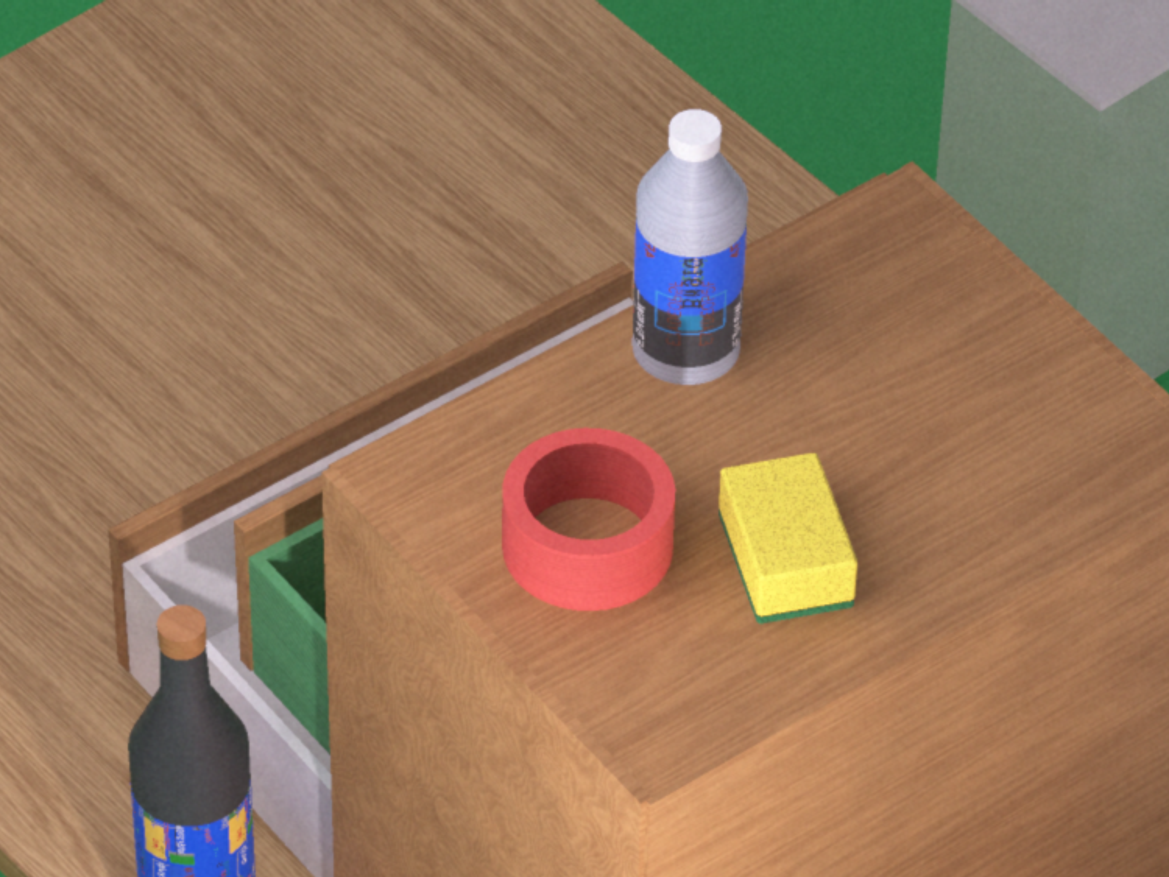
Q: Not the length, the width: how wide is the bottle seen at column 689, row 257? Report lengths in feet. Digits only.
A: 0.2
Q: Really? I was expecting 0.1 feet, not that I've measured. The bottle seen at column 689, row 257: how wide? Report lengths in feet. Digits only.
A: 0.2
